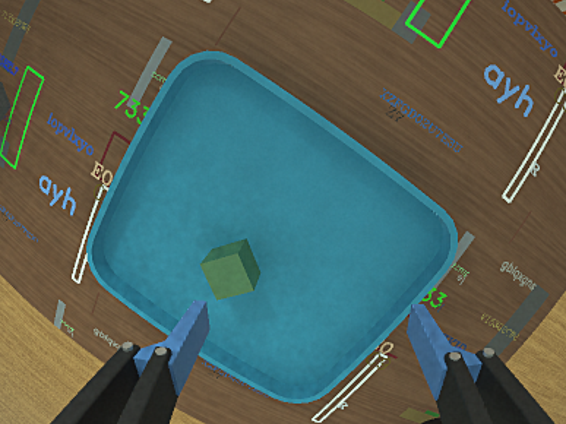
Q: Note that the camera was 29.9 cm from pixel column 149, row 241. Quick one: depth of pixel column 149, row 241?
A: 29.9 cm.
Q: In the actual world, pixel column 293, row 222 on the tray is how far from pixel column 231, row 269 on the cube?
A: 6.3 cm.
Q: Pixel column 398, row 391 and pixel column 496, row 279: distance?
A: 15.8 cm.
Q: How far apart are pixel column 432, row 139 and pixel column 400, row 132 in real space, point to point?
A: 2.8 cm.
